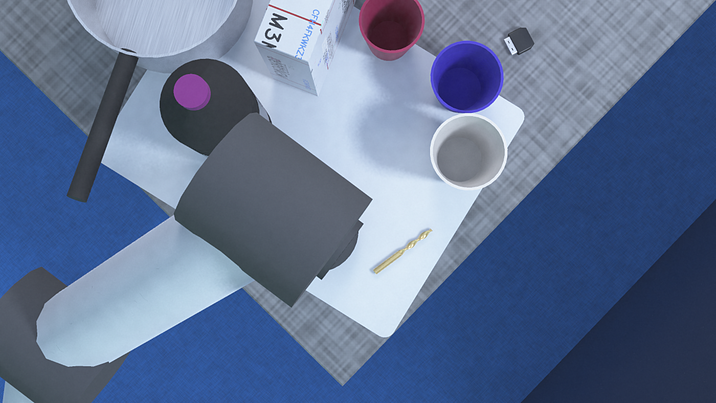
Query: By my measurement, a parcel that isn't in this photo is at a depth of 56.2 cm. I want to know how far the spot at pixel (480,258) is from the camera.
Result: 182 cm
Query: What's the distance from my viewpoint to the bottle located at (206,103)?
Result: 84.3 cm
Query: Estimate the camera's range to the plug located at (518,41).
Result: 113.7 cm
